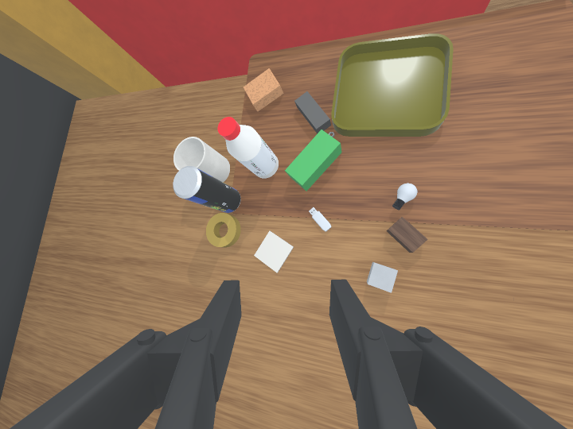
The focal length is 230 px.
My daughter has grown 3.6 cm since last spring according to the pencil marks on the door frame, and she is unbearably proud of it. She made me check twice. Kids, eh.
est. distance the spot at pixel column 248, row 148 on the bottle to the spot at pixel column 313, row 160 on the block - 11.5 cm.
